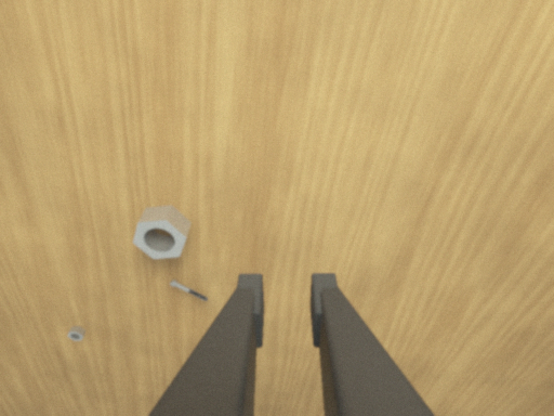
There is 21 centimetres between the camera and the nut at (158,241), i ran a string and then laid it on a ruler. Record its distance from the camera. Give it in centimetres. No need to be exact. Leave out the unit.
21
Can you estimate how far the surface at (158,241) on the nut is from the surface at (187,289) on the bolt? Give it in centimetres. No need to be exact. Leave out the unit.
4
